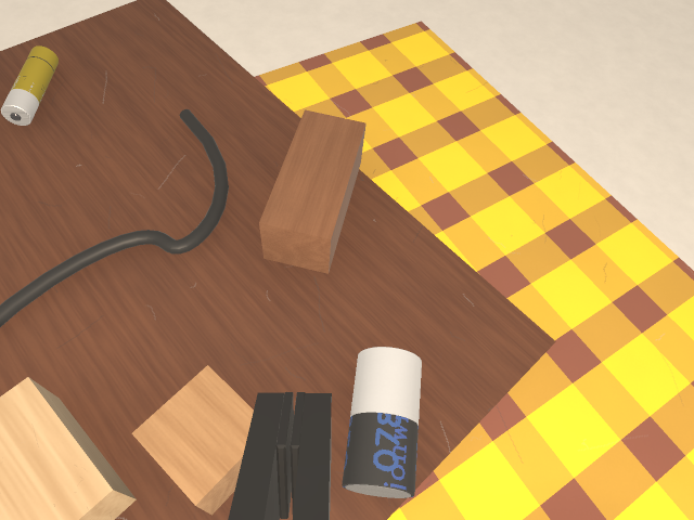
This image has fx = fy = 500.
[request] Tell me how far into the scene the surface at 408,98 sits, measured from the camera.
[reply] 12.2 in
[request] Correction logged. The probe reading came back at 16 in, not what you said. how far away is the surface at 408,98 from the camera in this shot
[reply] 16 in
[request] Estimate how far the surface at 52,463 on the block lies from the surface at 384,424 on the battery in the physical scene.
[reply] 5.7 in
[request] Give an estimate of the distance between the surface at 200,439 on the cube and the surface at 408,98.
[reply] 12 in
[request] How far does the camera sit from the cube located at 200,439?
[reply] 8.6 in
